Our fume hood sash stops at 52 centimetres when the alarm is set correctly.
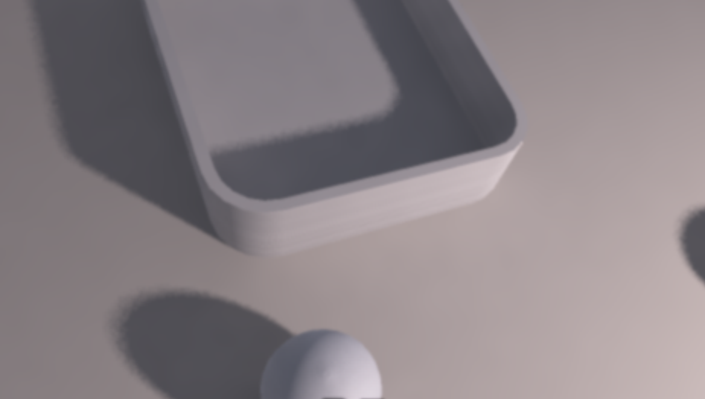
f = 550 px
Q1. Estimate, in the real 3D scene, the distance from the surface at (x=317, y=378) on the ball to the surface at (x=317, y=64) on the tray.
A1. About 18.1 centimetres.

